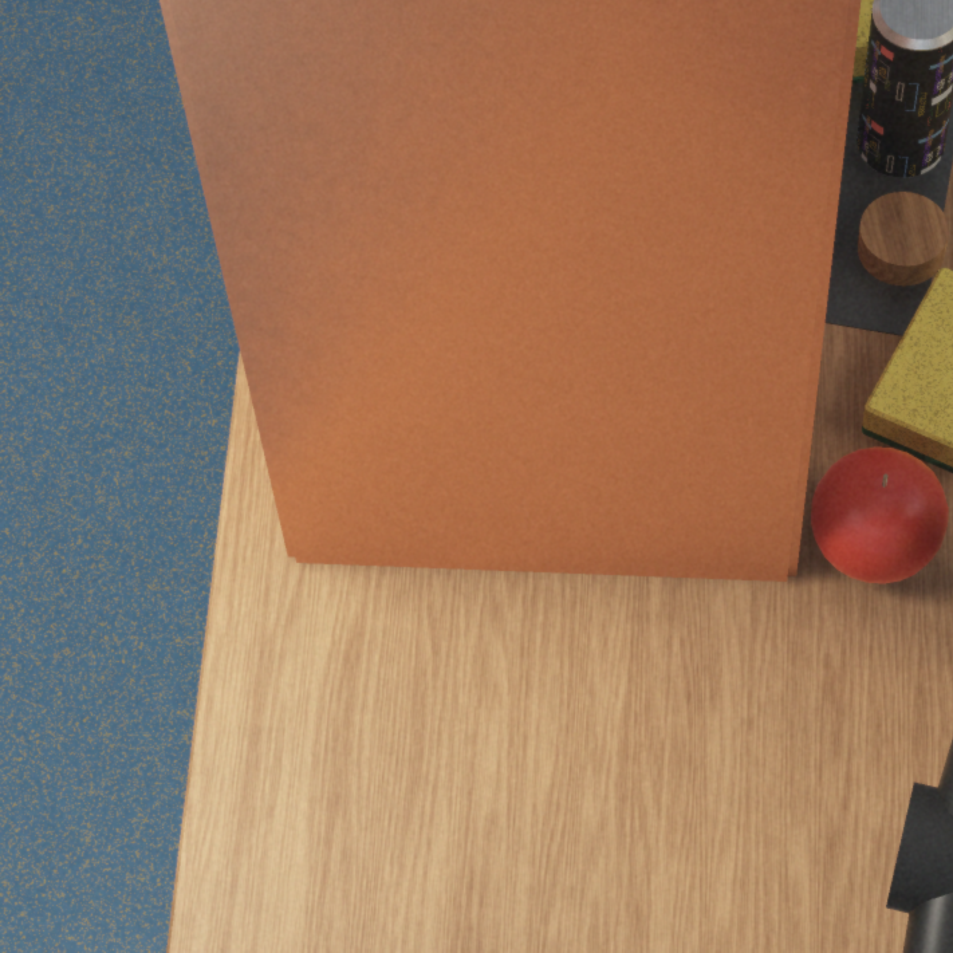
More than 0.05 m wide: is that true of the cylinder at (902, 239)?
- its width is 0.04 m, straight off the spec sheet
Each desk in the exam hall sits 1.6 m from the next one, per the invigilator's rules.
no
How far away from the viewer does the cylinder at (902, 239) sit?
1.3 m
